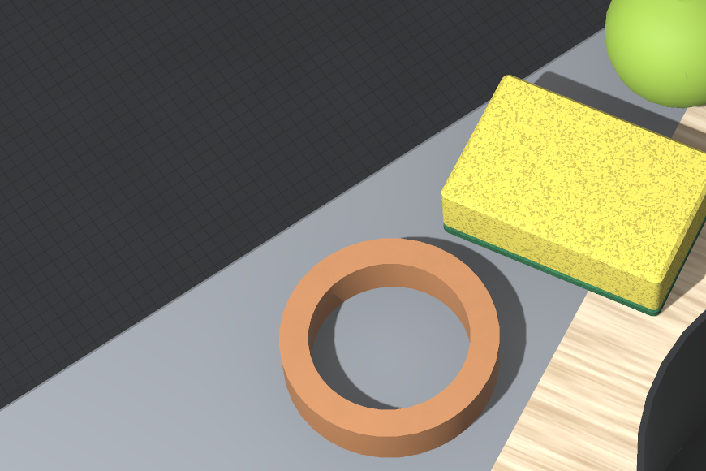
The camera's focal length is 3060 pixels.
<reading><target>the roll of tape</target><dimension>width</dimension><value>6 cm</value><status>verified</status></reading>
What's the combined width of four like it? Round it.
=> 24 cm
